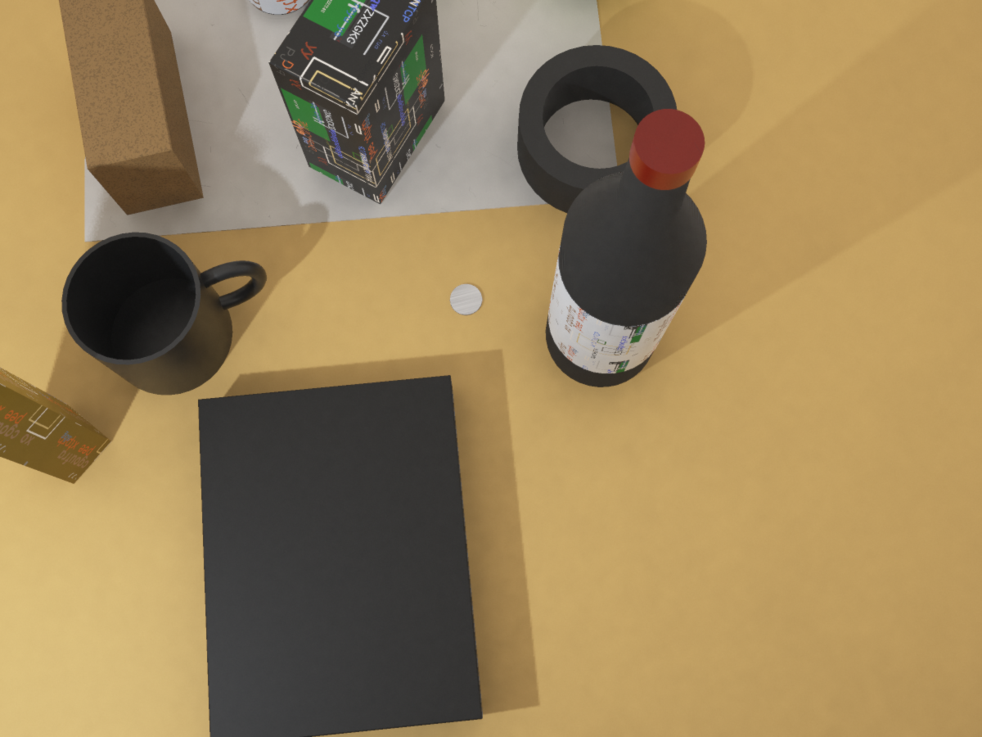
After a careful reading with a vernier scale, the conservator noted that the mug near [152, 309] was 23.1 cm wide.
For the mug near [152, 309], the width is 23.1 cm.
